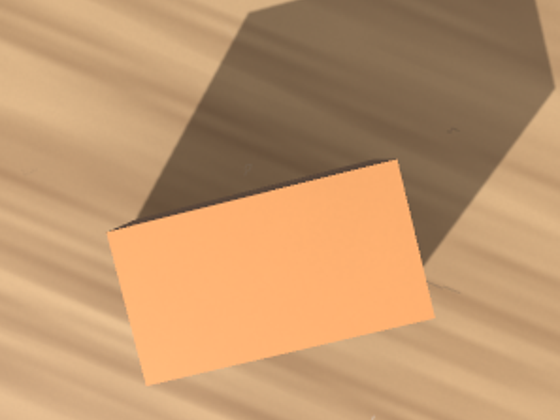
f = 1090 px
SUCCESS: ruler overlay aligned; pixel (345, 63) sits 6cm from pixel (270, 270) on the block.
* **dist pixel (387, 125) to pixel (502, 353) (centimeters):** 5
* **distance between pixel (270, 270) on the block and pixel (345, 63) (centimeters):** 6
